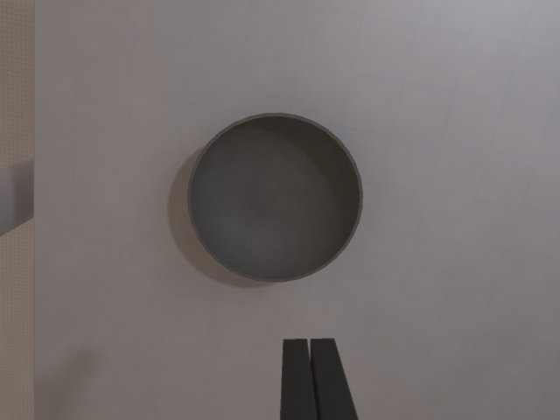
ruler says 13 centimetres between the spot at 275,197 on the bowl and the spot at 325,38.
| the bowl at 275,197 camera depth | 35.7 centimetres |
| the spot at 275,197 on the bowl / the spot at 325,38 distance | 13 centimetres |
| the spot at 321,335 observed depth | 39.9 centimetres |
